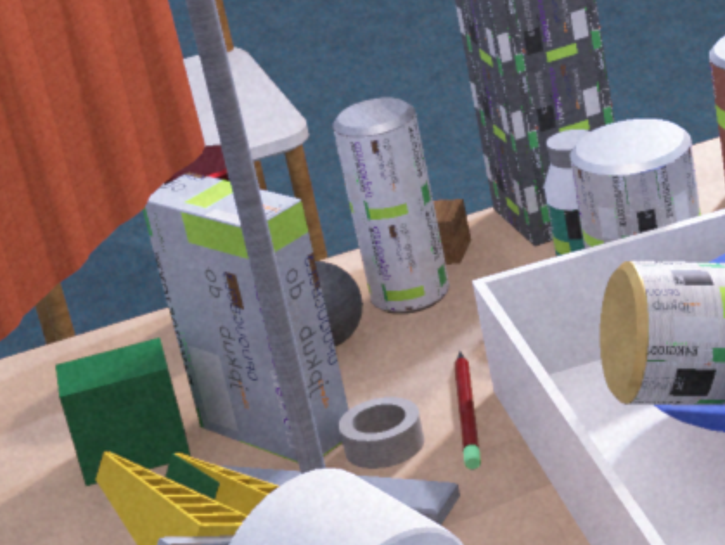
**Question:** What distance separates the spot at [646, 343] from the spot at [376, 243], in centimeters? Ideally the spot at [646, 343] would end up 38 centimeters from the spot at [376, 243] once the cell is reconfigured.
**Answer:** 33.5 centimeters.

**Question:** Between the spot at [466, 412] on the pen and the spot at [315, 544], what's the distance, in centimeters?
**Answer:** 50.3 centimeters.

